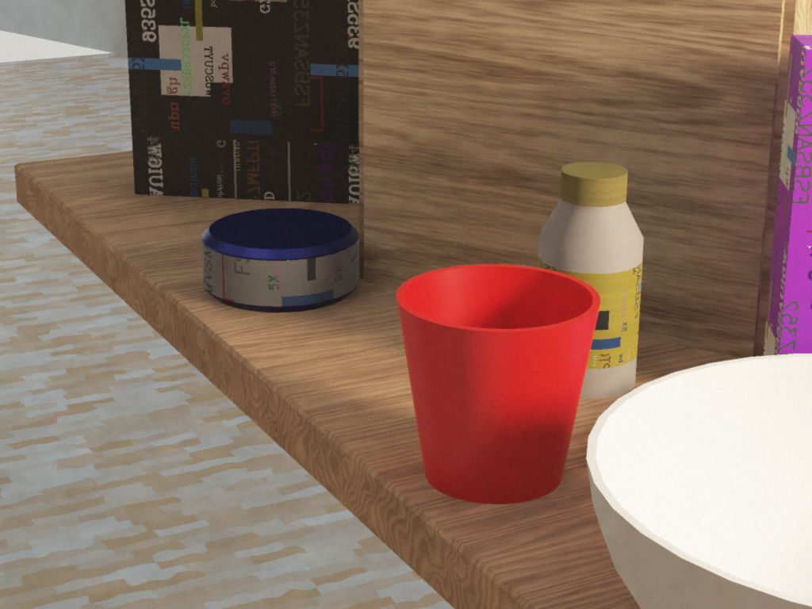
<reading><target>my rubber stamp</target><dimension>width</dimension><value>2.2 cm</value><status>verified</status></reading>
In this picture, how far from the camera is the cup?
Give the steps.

Actual size ≈ 6.8 cm
Edges: (411, 384), (582, 384)
Size in pixels = 582 - 411 = 171 px
Focal length ≈ 1620 px
Depth = focal length × actual size / size in pixels = 1620 × 6.8 / 171 = 64.4 cm
